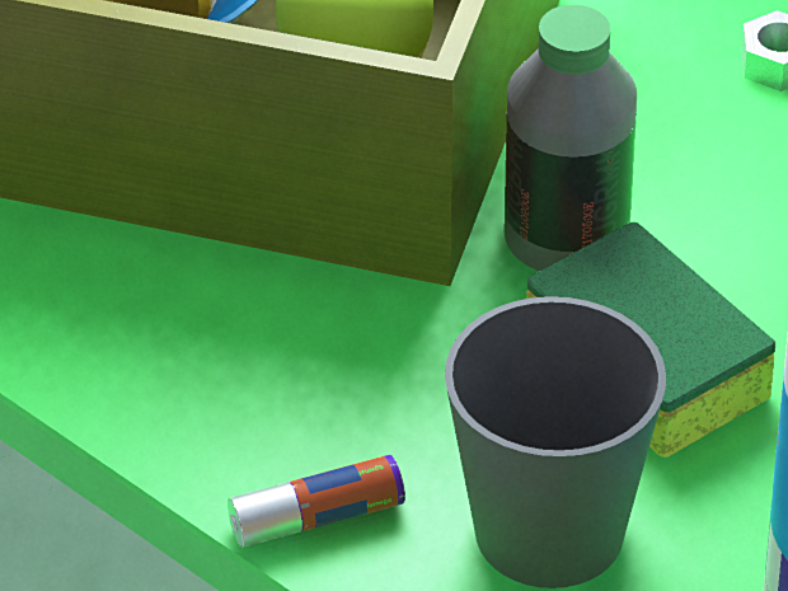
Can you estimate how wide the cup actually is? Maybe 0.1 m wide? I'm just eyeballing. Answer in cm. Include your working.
Depth ≈ 149.7 cm
Endpoints: (460, 459), (655, 421)
Size in the image = sqrt((655 - 460)^2 + (459 - 421)^2) = 199 px
Focal length ≈ 3850 px
Real size = depth * size in the image / focal length = 149.7 * 199 / 3850 = 7.7 cm
